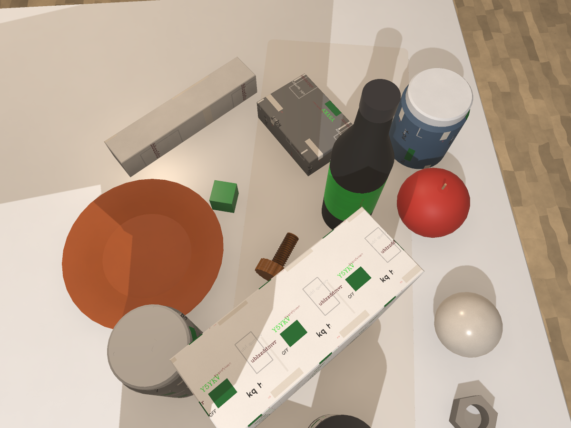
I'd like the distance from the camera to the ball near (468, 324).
~46 cm
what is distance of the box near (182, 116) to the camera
~58.7 cm
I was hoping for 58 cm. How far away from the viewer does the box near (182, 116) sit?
~58.7 cm
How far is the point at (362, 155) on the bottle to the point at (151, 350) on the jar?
~24.1 cm
